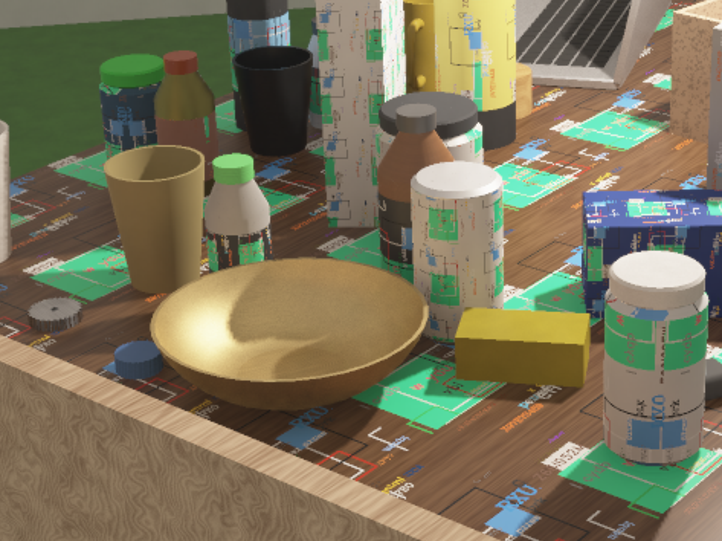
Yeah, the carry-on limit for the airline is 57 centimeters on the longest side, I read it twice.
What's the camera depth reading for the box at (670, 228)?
Roughly 123 centimeters.
